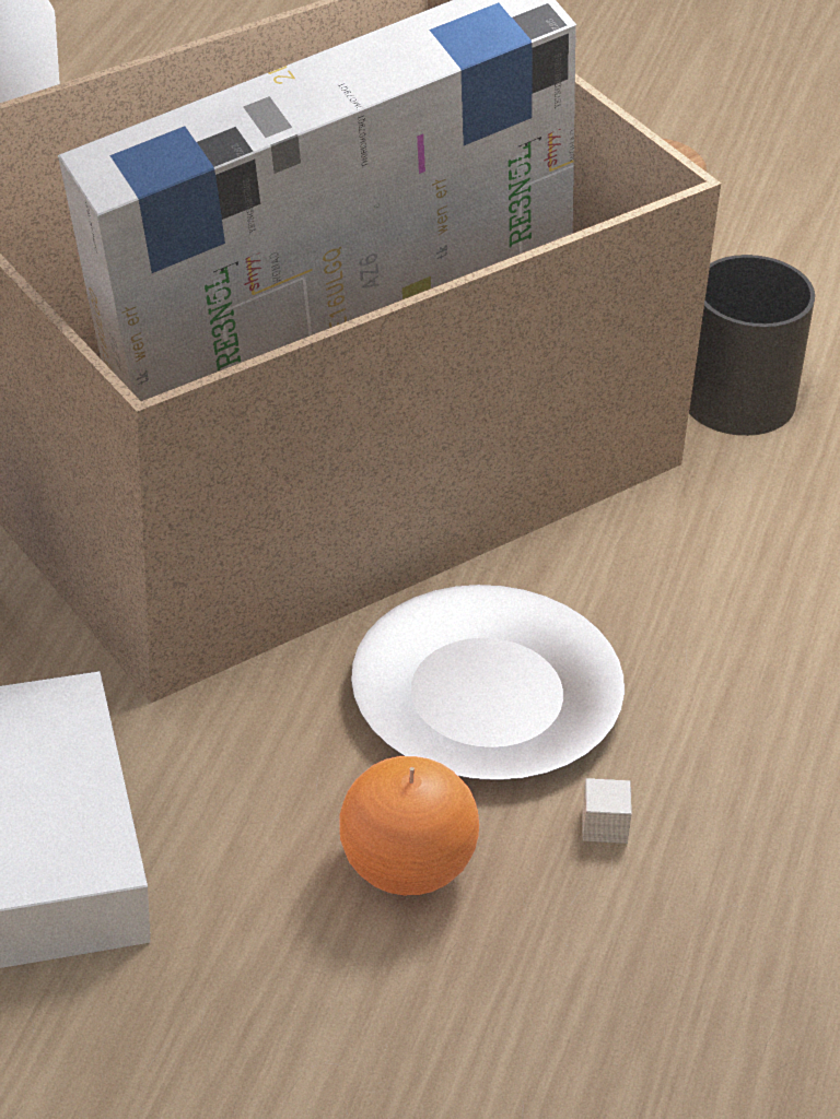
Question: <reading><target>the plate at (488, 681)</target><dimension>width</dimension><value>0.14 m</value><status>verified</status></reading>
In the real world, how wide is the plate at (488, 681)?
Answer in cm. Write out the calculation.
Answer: Physical size ≈ 14.0 cm (given)
Answer: 14.0 cm
